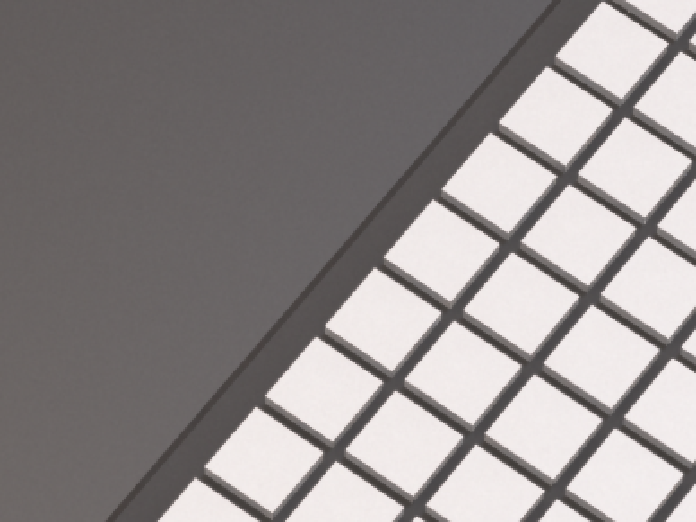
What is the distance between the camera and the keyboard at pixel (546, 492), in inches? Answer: 40.1 inches.
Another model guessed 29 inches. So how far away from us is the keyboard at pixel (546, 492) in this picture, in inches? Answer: That's 40.1 inches.
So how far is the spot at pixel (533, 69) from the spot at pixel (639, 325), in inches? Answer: Straight line: 2.4 inches.
